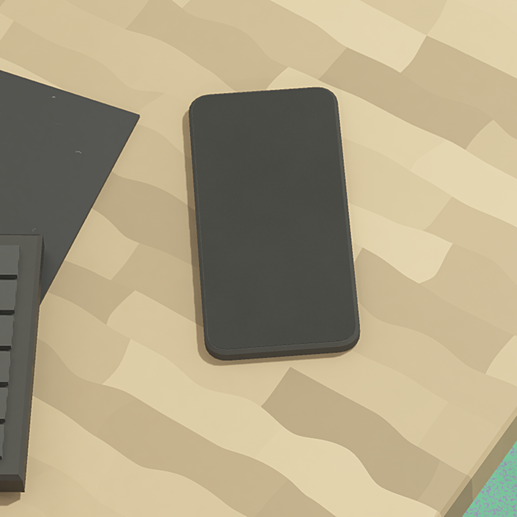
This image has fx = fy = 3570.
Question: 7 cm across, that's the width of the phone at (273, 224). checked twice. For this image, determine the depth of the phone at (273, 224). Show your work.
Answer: Real span = 7.0 cm (given)
Edge pixels: (197, 229), (349, 218)
Span in the image = √((349 − 197)² + (229 − 218)²) = 152 px
Distance from the camera = focal length × real span / span in the image = 3570 × 7.0 / 152 = 164.4 cm
